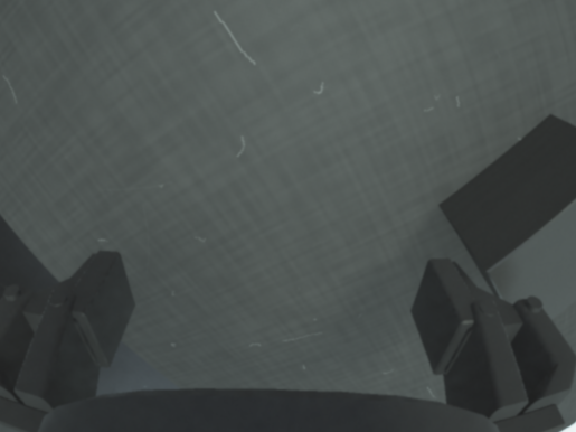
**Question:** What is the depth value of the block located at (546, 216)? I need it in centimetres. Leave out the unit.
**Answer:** 6.9

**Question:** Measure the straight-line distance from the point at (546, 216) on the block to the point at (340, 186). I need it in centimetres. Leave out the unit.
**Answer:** 5.8

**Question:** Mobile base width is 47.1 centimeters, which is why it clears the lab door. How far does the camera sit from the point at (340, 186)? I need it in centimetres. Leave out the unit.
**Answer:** 10

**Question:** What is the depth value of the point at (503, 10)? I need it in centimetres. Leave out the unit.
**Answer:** 7.2

